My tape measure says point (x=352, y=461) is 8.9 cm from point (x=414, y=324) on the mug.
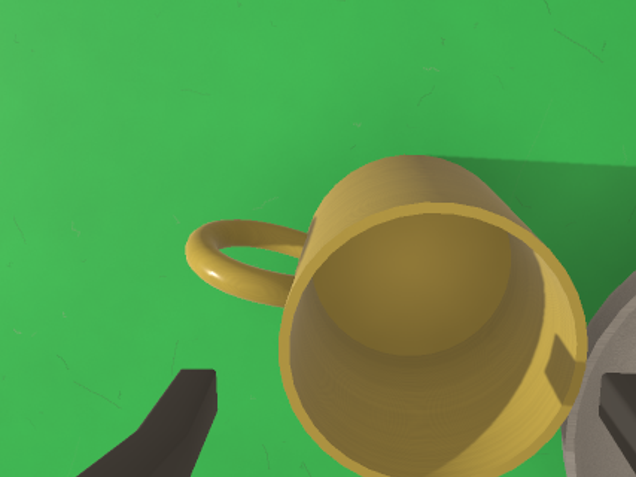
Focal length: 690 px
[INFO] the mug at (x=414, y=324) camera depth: 28.2 cm
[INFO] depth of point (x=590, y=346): 22.5 cm
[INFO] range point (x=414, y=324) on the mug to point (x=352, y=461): 8.9 cm
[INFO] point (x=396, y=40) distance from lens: 25.7 cm
